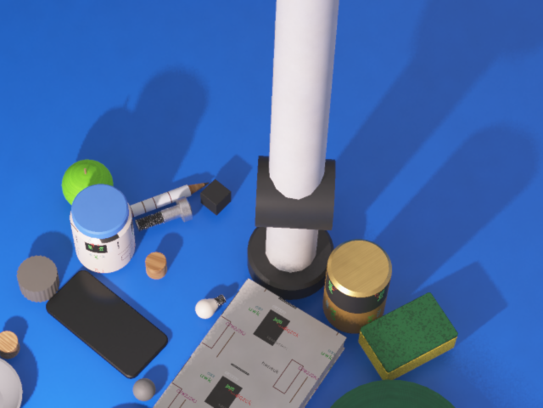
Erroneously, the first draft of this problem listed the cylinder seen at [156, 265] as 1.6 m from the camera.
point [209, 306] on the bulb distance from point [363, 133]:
0.32 m
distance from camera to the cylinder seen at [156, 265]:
1.89 m
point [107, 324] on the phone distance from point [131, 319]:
0.03 m
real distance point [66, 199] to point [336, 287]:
0.36 m
